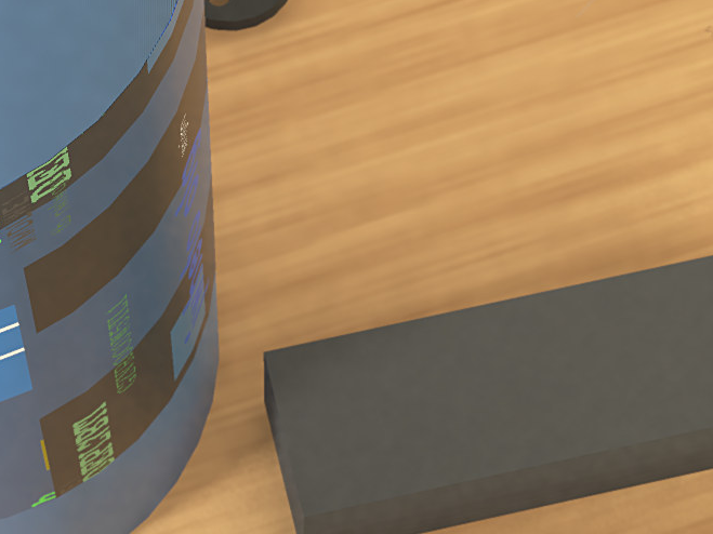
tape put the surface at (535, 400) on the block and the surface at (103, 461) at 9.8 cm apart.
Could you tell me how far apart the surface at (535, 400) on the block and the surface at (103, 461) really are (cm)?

9.8 cm

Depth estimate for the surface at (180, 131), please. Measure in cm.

53.7 cm

